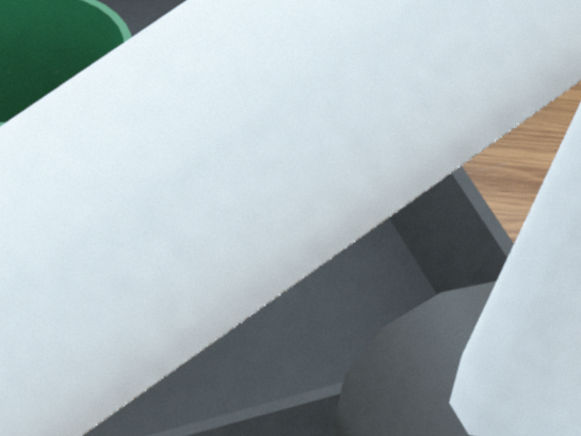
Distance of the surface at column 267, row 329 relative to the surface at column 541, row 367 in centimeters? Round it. 30 cm.
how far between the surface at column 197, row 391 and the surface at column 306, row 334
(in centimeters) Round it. 5 cm.
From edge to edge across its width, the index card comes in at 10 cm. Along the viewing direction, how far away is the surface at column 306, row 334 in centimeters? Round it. 119 cm.
